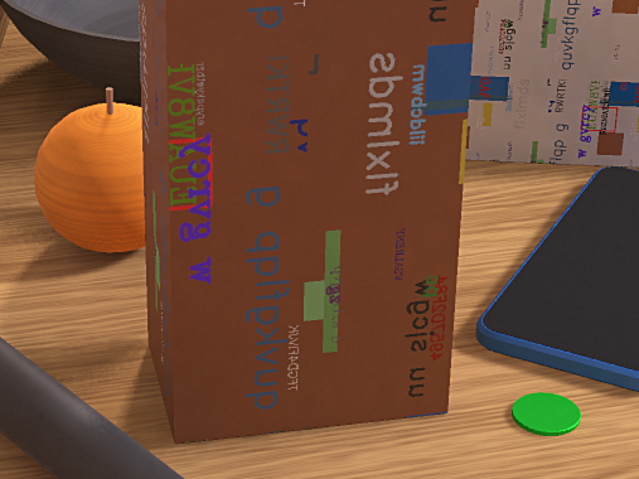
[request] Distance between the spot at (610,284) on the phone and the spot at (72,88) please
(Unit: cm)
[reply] 28.5 cm
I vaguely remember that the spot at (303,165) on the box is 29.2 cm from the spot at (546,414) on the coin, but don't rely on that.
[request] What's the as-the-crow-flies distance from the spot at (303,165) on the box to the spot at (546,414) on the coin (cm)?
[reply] 12.9 cm
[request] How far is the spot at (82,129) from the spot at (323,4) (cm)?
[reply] 17.6 cm
